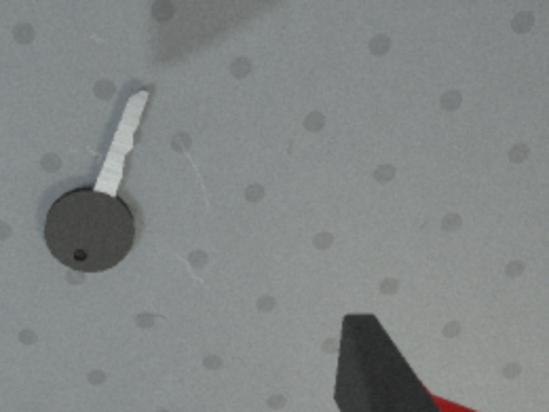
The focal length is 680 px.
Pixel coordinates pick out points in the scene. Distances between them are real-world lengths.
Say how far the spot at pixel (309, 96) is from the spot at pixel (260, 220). approx. 0.04 meters
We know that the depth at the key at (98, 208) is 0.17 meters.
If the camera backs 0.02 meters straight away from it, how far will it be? 0.19 meters
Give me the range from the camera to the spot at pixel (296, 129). approx. 0.18 meters
